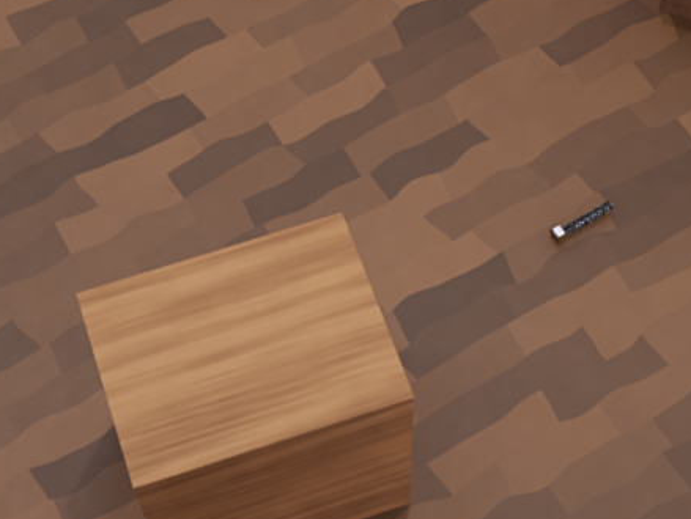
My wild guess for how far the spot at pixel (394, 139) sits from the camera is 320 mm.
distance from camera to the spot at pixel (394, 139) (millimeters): 477
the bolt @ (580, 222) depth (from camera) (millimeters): 459
